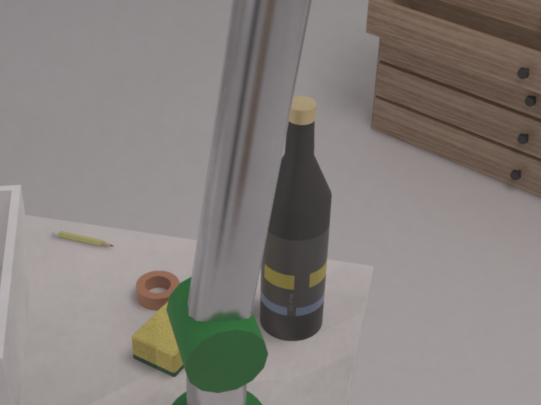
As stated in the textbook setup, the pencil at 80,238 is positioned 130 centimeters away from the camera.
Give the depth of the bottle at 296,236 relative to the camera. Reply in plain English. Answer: The scene depth at the bottle at 296,236 is 108 centimeters.
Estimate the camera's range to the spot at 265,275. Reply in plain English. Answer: The depth of the spot at 265,275 is 113 centimeters.
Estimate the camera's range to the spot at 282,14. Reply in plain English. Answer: The spot at 282,14 has a depth from the camera of 75 centimeters.
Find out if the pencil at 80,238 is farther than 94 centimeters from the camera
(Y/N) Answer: Y
